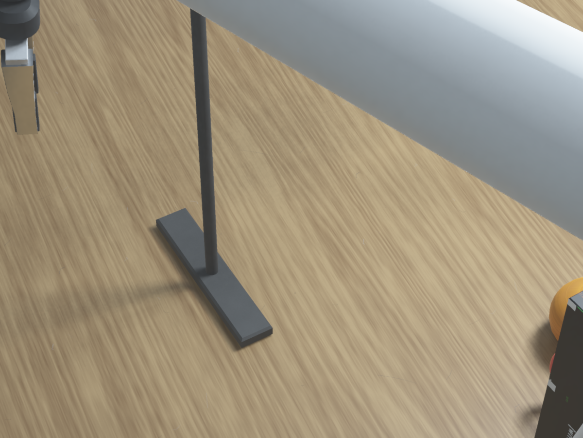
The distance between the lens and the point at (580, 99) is 51 centimeters.
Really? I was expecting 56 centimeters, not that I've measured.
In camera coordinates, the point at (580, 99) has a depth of 51 centimeters.
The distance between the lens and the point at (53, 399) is 109 centimeters.
